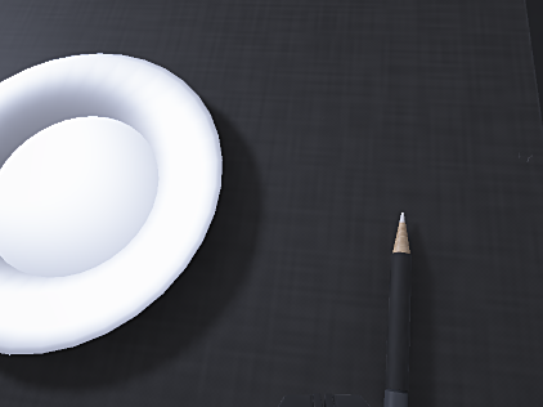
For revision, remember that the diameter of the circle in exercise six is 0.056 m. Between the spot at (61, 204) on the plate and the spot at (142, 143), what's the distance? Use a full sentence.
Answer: Measured in 3D, the distance from the spot at (61, 204) on the plate to the spot at (142, 143) is 0.051 m.
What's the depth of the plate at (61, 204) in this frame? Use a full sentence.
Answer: The z-distance from the camera to the plate at (61, 204) is 0.224 m.
